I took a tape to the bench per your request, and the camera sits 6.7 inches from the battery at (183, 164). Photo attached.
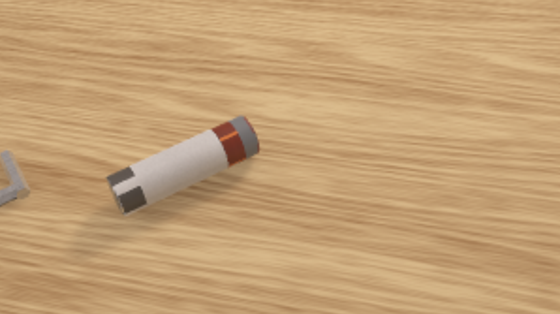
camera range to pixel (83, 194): 7 inches
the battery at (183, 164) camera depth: 6.7 inches
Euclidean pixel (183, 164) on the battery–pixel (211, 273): 1.1 inches
